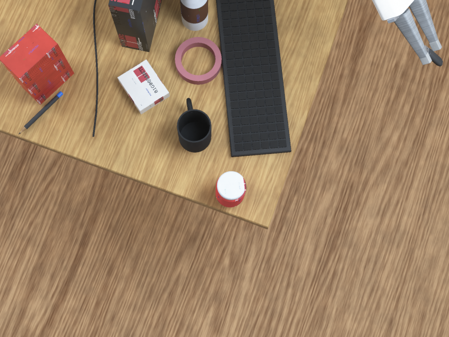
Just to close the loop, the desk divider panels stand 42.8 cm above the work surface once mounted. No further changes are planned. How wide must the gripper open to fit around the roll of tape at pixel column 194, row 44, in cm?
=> Roughly 10.2 cm
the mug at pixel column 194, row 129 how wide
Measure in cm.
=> Roughly 7.5 cm
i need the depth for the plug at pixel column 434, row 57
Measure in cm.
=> Roughly 115.3 cm
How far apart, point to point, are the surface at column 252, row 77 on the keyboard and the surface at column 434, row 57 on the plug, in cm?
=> Roughly 46.1 cm
